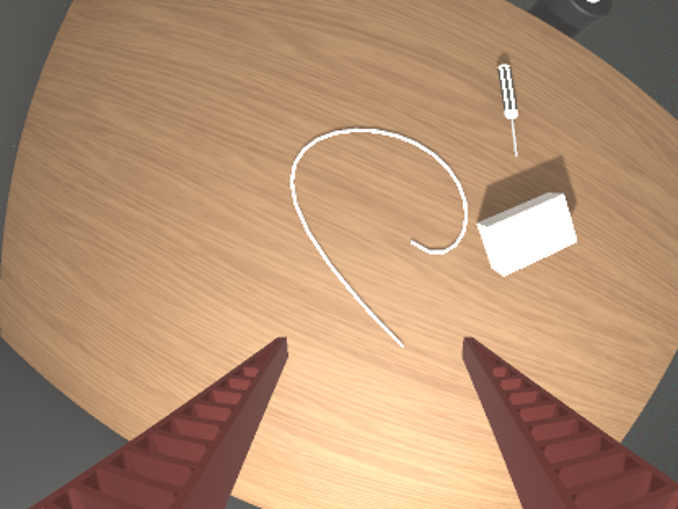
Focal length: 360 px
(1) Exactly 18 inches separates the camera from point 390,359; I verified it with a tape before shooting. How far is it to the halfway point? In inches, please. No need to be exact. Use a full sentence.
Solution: That comes to 9 inches.
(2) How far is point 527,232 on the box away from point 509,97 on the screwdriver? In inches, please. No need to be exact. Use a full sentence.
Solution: In the real scene, point 527,232 on the box and point 509,97 on the screwdriver are separated by 6 inches, point to point.
